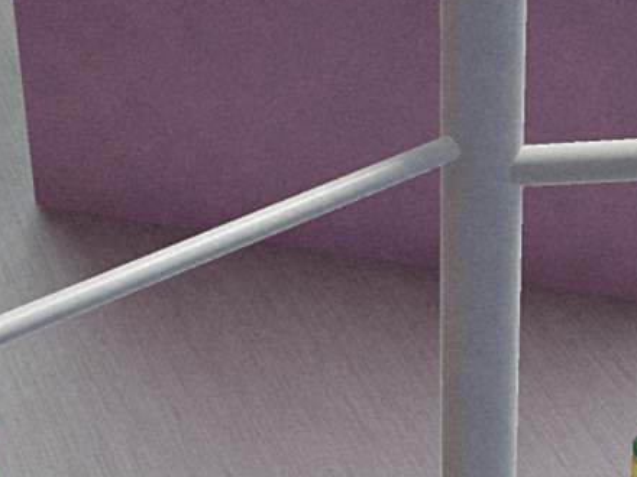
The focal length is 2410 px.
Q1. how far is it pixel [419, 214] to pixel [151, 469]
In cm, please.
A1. 15.6

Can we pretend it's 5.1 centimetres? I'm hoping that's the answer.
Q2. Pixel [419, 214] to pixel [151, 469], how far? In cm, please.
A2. 15.6

